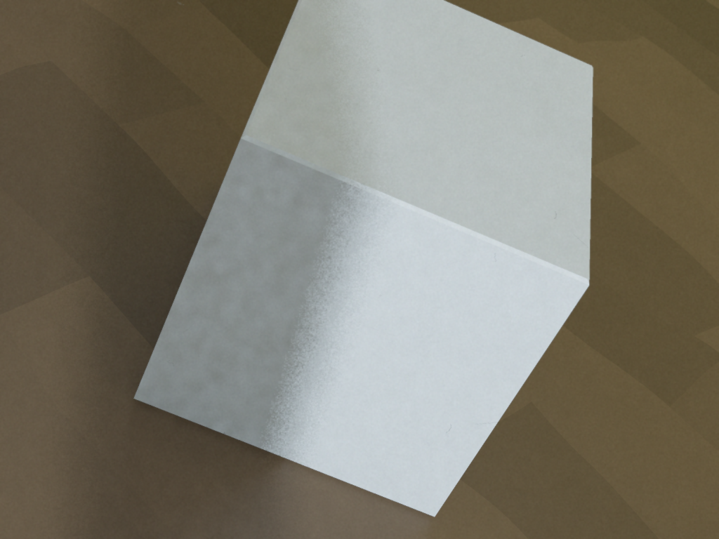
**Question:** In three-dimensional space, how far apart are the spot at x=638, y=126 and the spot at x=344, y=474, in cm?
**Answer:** About 27 centimeters.

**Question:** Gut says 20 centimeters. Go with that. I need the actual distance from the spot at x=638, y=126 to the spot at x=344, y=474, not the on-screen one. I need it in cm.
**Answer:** Straight line: 27 centimeters.

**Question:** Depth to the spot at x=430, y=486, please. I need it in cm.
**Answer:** 34.8 centimeters, roughly.

